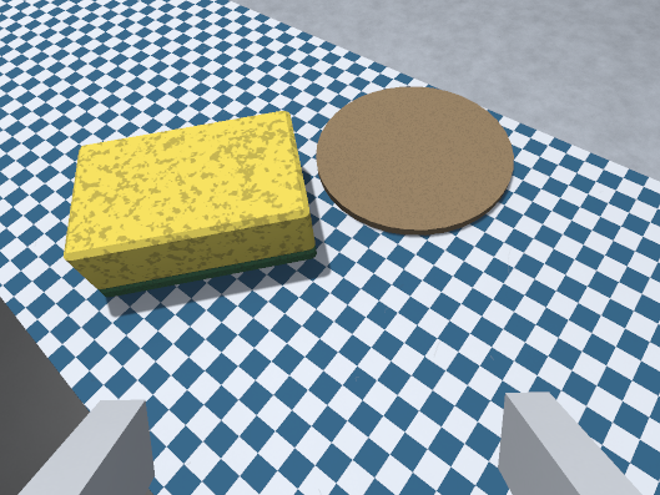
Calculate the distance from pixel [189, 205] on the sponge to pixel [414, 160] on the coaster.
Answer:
10.2 cm
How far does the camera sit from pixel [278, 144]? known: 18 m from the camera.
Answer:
That 18 m doesn't fit this picture. I'd estimate 17.9 cm.
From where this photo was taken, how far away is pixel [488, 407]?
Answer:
15 cm
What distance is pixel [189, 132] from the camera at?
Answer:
18.6 cm
